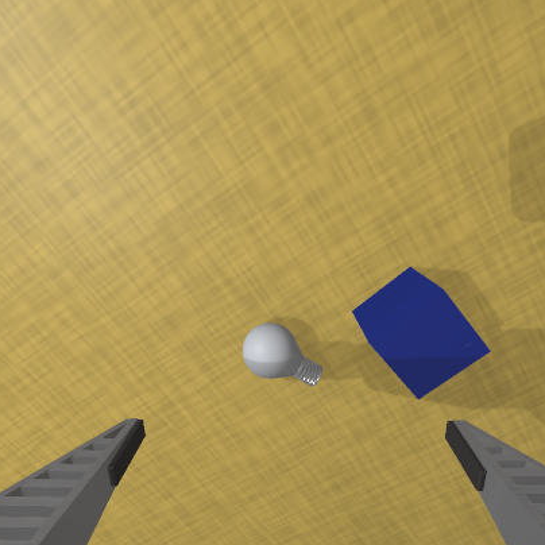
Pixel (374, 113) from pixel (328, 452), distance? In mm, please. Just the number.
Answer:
184
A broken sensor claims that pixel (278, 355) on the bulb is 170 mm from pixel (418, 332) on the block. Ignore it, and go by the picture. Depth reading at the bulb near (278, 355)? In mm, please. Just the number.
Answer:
158
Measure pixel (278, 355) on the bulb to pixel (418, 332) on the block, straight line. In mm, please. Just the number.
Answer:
61
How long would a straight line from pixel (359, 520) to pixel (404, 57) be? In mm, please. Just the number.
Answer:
260
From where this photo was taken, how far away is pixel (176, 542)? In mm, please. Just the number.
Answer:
224
